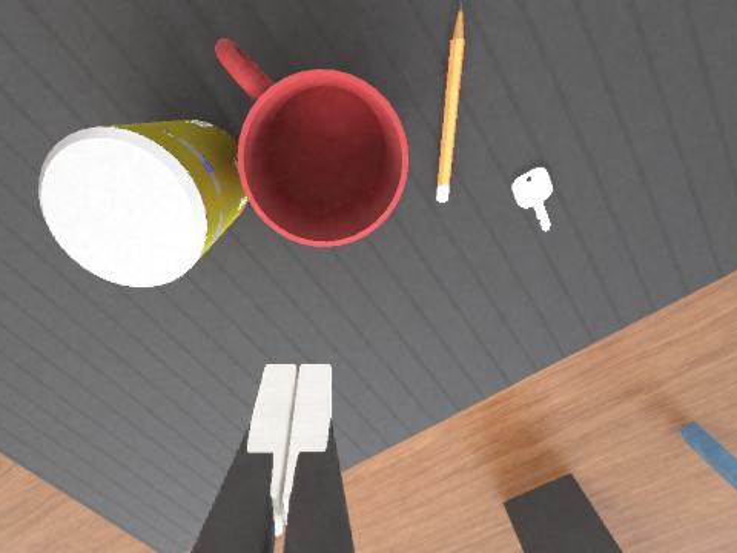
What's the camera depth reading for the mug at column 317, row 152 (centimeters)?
25.2 centimeters
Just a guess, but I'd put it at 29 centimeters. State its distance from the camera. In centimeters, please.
25.2 centimeters
